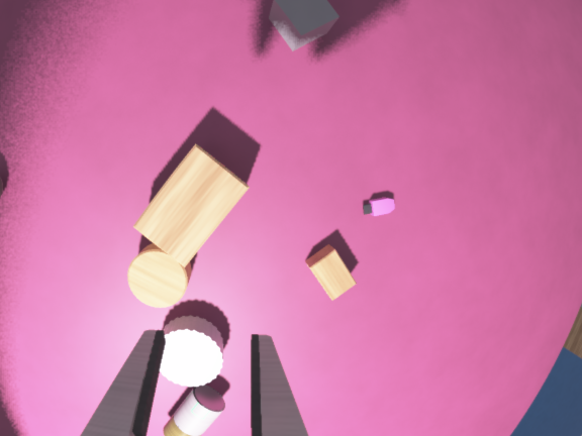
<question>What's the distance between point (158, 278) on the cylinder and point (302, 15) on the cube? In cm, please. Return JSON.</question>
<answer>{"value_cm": 21.3}</answer>
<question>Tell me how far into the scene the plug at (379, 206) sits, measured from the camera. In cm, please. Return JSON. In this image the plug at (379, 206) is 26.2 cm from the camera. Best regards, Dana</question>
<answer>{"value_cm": 26.2}</answer>
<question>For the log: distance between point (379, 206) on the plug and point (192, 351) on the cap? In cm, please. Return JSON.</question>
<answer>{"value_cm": 18.6}</answer>
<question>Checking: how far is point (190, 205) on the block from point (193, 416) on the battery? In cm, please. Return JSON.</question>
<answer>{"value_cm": 18}</answer>
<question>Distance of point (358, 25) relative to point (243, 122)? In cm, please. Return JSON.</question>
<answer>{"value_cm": 13}</answer>
